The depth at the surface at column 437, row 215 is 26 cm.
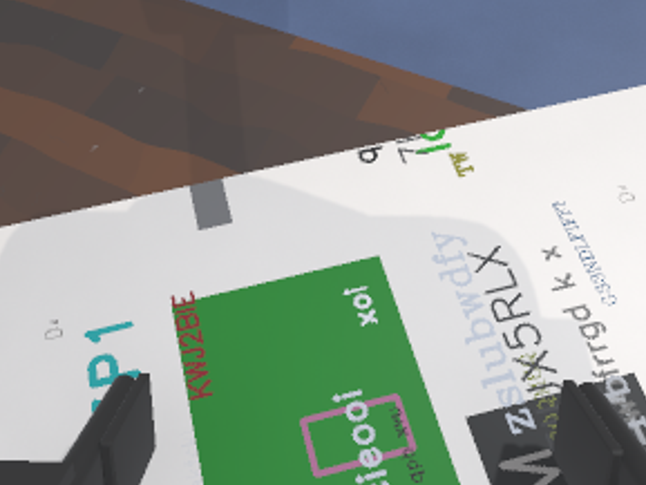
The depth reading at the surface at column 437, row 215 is 26 cm.
